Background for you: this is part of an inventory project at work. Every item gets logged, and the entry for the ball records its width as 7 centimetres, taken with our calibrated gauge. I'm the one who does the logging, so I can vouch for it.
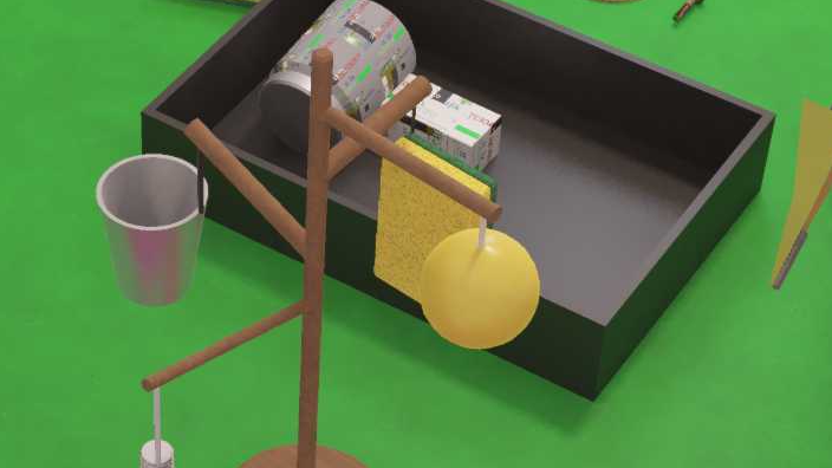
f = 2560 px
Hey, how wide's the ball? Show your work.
Actual size = 7.0 cm (given)
There's nothing to calculate: the width is 7.0 cm.
